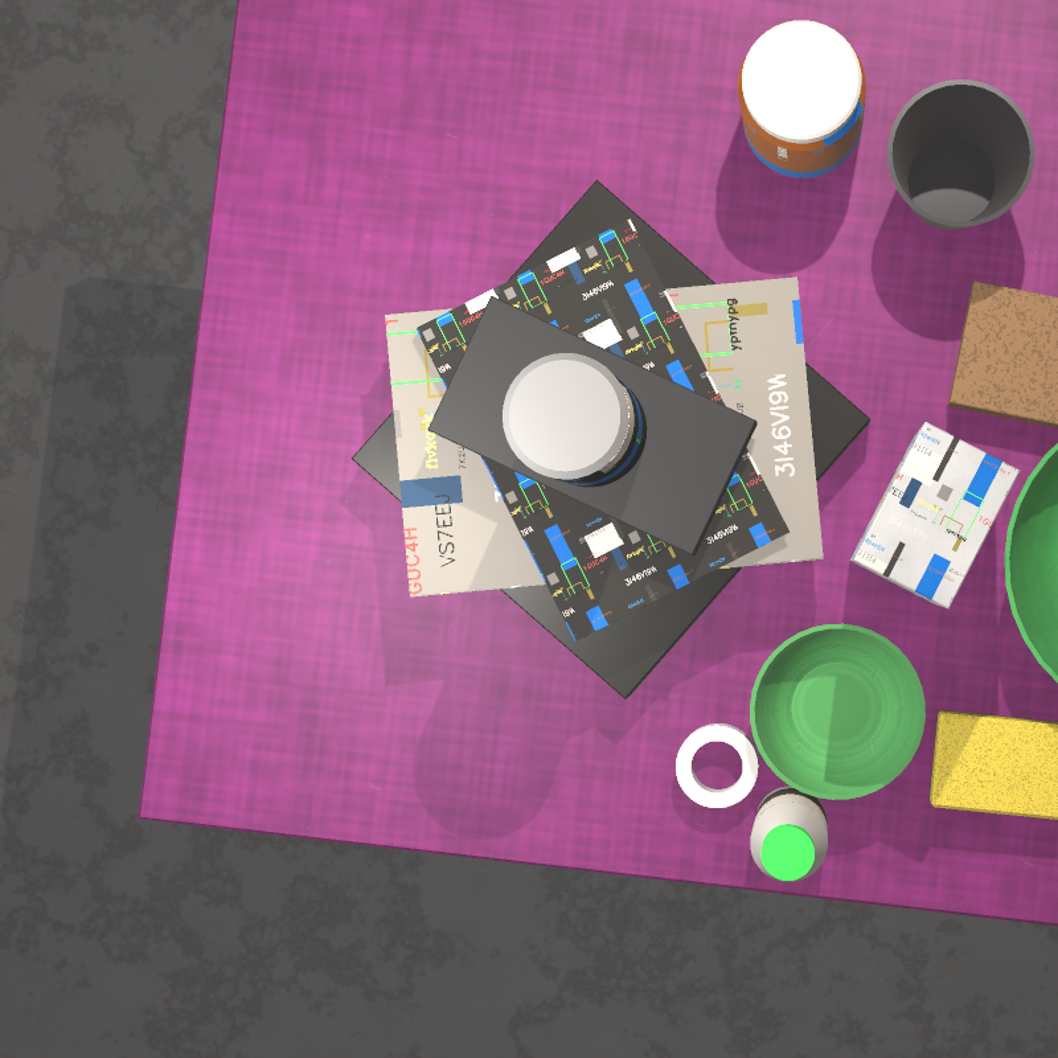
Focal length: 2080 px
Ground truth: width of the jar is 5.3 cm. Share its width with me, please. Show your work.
Physical span = 5.3 cm (as stated)
There's nothing to calculate: the width is 5.3 cm.
